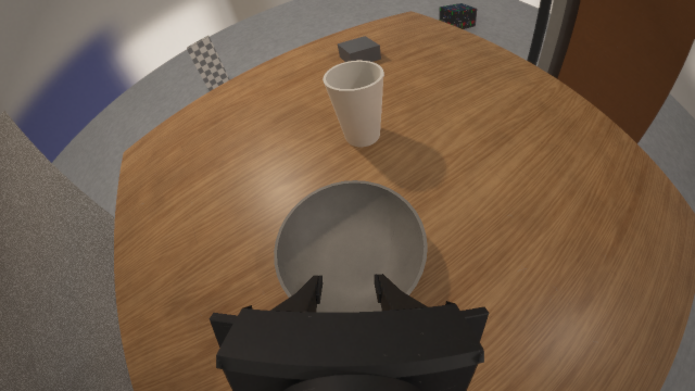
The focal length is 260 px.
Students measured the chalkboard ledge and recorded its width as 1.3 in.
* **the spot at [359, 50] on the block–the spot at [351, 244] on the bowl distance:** 13.7 in
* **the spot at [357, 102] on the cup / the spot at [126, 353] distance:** 16.5 in
